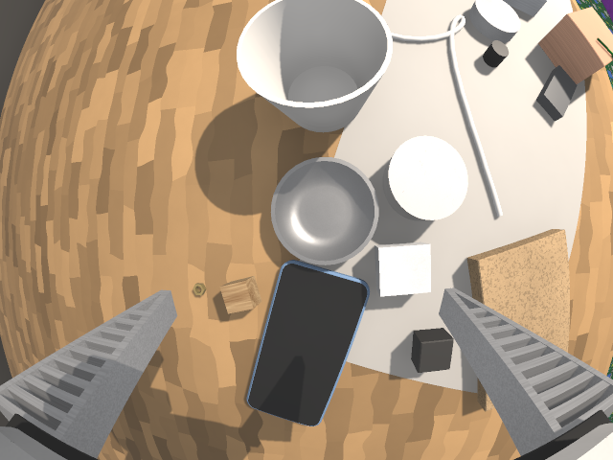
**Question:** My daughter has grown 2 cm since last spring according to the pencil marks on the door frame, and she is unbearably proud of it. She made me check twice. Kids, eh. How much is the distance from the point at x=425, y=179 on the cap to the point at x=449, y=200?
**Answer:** ~2.2 cm.

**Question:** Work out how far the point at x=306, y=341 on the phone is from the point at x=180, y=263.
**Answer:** ~12.7 cm.

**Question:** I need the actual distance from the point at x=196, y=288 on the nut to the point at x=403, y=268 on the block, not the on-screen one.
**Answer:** ~16.8 cm.

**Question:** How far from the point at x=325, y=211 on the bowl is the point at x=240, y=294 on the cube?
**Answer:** ~8.8 cm.

